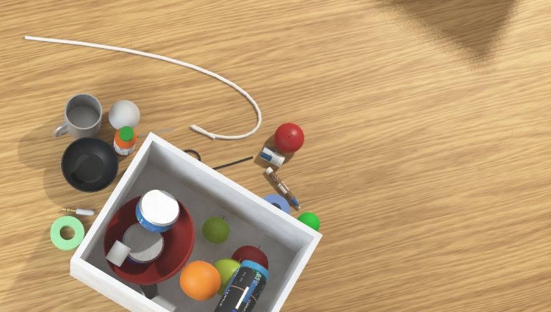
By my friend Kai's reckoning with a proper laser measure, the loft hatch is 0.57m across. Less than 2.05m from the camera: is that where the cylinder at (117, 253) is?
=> no
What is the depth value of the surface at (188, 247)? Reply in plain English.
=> 2.91m from the camera.
